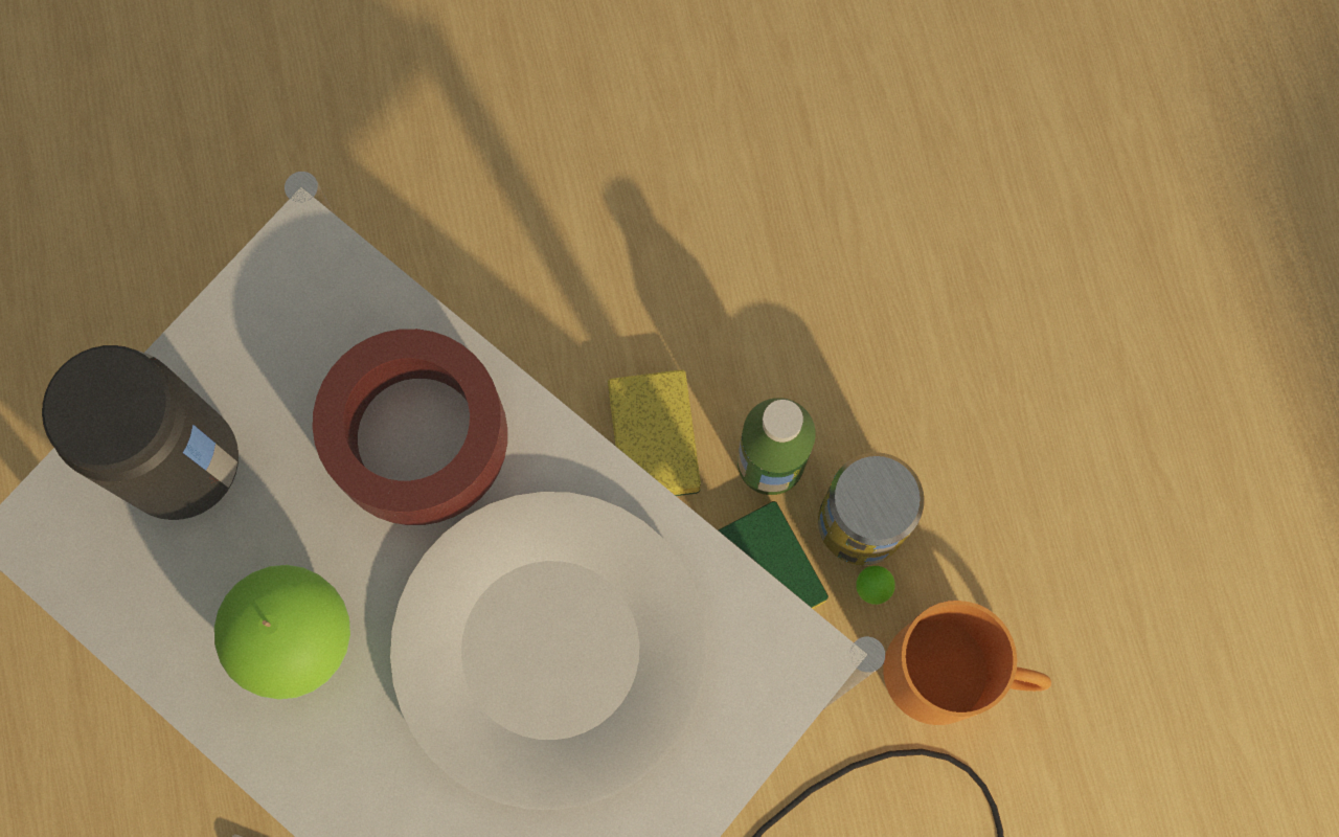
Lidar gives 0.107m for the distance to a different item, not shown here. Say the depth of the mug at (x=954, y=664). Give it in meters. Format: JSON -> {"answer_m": 1.387}
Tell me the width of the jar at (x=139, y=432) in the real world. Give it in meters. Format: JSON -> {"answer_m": 0.072}
